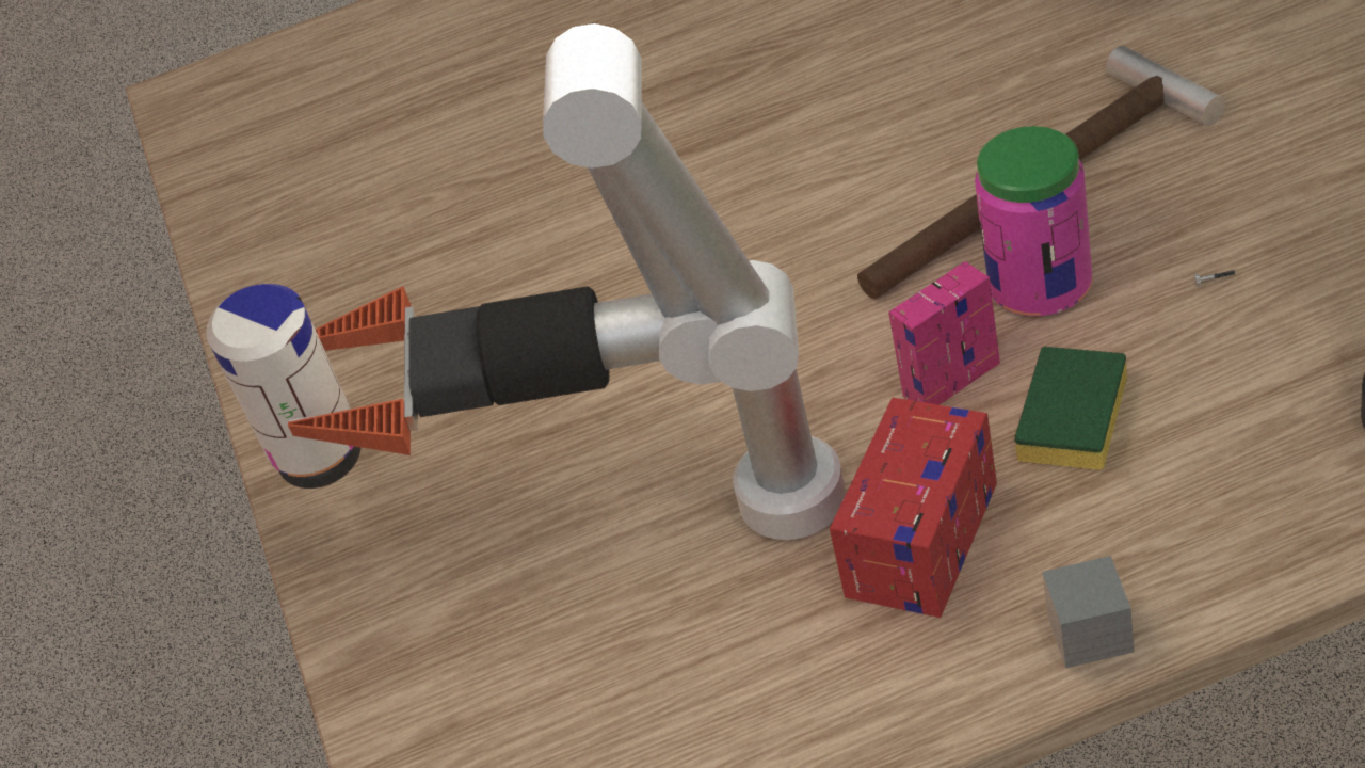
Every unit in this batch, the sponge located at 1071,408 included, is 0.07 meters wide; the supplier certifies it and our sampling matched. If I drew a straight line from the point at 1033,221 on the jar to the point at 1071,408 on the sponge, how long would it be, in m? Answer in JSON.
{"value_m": 0.15}

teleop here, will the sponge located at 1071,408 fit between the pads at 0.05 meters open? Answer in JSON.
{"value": false}

